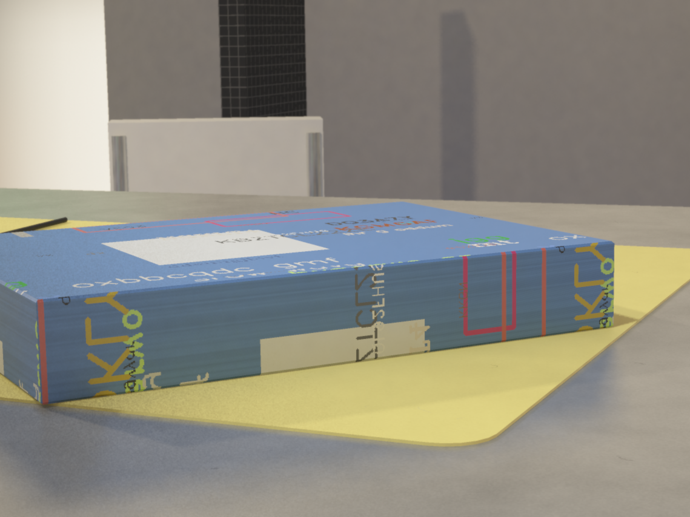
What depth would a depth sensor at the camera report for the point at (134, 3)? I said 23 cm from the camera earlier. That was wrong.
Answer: Approximately 612.5 cm.
